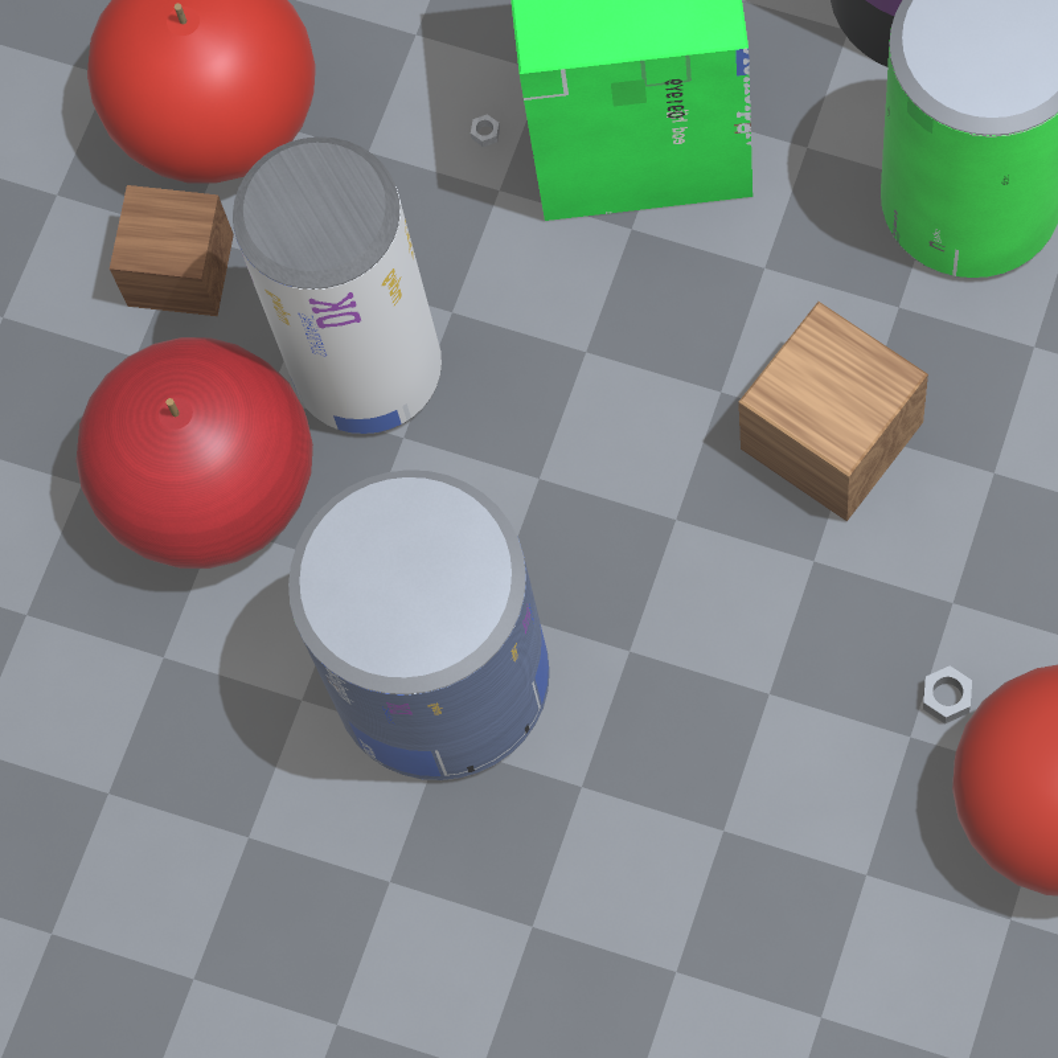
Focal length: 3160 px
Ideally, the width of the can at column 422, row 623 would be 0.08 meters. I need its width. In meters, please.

0.07

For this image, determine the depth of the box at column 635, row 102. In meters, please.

1.07

